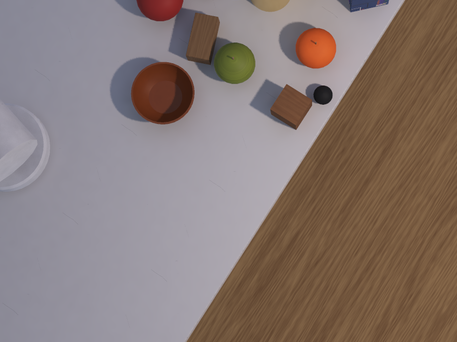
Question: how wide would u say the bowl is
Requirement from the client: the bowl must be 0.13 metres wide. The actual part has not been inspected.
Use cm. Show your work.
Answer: Depth ≈ 199.2 cm
Edges: (131, 93), (194, 93)
Size in the image = 194 − 131 = 63 px
Focal length ≈ 1200 px
Physical size = depth × size in the image / focal length = 199.2 × 63 / 1200 = 10.5 cm
